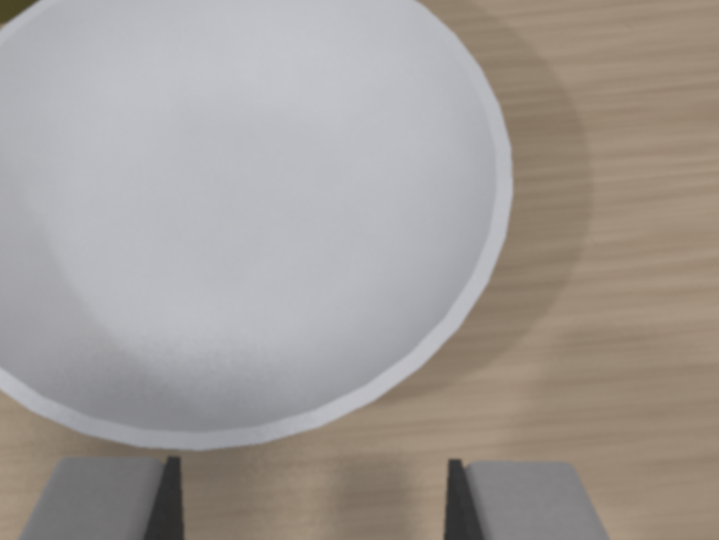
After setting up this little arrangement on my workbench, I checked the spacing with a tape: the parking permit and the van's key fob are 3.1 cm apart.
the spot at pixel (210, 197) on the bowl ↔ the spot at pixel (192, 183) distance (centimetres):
0.6
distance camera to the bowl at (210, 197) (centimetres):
20
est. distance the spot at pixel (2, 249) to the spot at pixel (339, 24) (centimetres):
8.9
